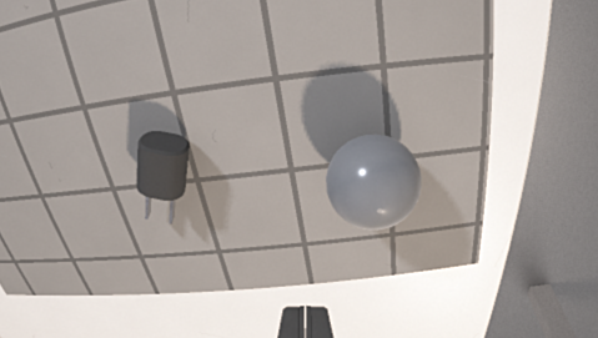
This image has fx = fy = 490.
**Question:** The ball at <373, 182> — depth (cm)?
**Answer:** 19.3 cm.

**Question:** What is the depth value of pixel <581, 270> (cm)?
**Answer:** 142.4 cm.

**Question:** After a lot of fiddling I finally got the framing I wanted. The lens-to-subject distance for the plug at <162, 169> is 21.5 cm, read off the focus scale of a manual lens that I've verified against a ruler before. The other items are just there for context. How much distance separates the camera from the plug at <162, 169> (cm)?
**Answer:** 21.5 cm.

